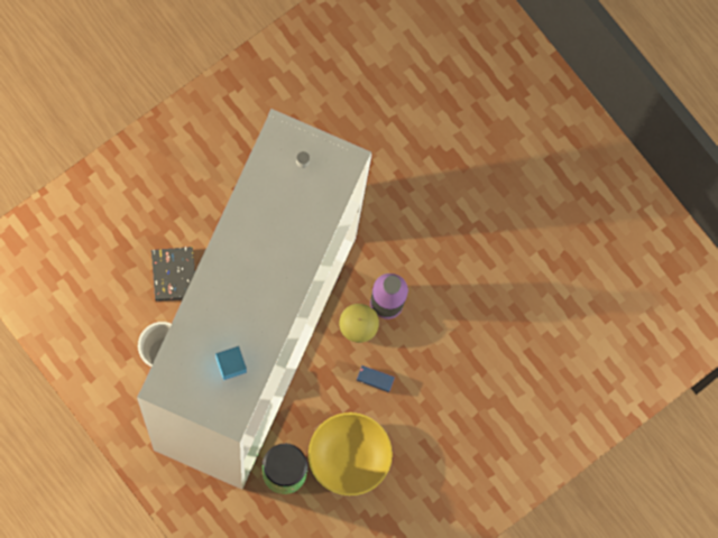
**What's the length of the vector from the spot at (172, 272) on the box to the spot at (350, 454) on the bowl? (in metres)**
about 0.44 metres

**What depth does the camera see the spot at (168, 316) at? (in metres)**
about 4.05 metres

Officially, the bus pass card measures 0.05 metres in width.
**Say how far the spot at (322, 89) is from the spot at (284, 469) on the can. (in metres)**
about 0.7 metres

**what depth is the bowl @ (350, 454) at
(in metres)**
about 4.01 metres

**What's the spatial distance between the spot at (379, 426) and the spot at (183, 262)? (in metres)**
about 0.44 metres

